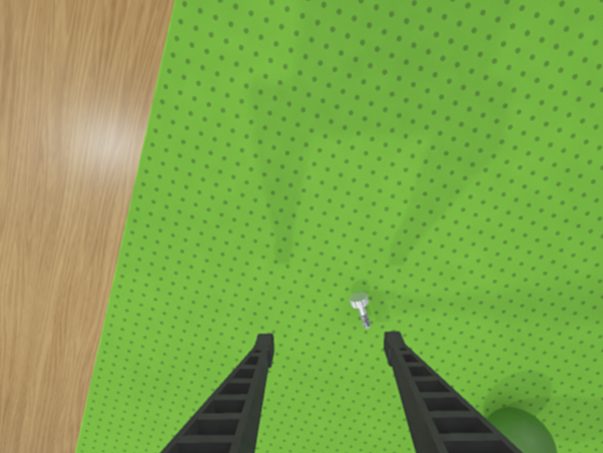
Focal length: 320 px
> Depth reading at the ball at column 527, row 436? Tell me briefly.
Roughly 20.1 centimetres from the viewpoint.
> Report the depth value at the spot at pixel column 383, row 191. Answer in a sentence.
It's about 19.2 centimetres away.
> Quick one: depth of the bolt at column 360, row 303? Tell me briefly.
Close to 20.3 centimetres.
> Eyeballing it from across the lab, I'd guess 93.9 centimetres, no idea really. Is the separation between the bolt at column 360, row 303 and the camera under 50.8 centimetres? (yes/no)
Yes.
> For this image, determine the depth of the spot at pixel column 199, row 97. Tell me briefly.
Depth: 18.4 centimetres.
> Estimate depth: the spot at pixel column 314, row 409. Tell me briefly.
24.7 centimetres from the camera.
